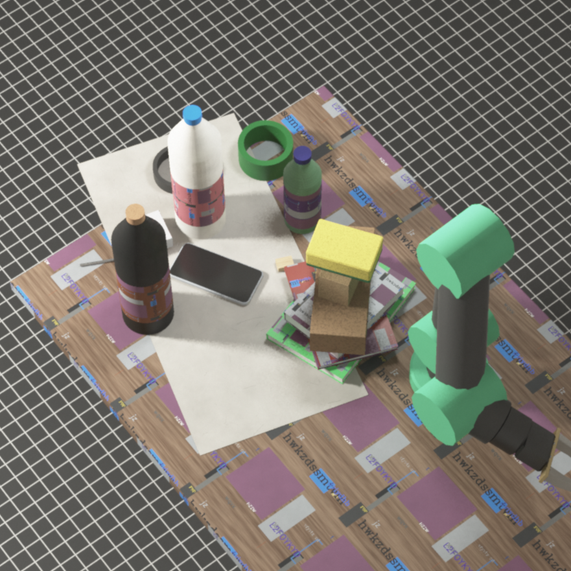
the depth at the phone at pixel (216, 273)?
Estimated at 346 cm.
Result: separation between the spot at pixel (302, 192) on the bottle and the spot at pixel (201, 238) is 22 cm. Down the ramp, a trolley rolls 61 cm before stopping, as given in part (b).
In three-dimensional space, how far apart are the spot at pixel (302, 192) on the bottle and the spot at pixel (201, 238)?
It's 22 cm, as stated.
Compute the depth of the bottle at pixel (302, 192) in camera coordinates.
It's 348 cm away.
